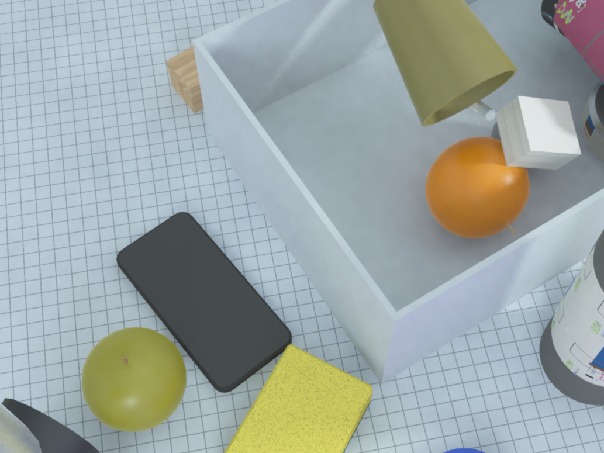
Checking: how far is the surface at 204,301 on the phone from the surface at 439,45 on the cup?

approx. 10.1 in

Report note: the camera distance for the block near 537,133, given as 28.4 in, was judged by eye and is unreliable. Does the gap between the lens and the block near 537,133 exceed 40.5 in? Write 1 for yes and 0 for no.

0

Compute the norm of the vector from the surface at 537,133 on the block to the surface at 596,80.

approx. 7.1 in

